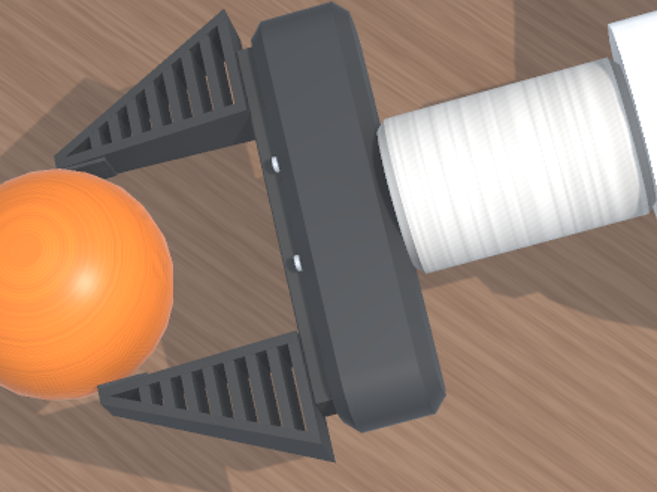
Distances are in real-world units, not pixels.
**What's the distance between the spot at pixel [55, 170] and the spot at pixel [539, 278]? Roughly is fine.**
22 cm.

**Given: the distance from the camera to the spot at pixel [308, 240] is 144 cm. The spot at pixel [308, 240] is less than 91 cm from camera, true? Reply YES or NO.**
NO.

